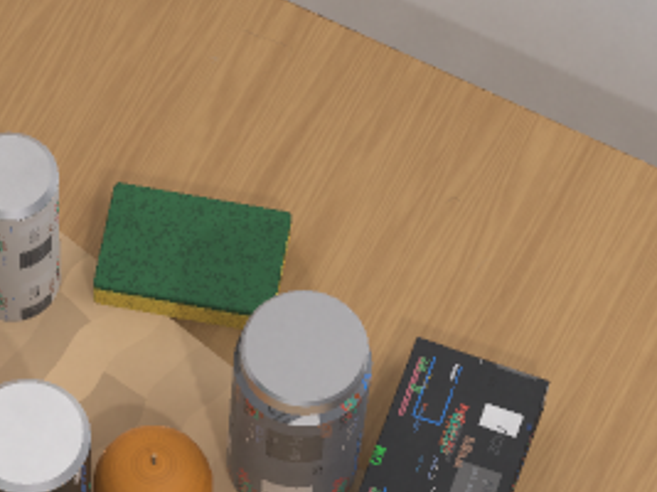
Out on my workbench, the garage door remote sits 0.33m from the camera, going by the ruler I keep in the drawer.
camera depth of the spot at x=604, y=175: 2.44m
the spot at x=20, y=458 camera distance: 2.21m
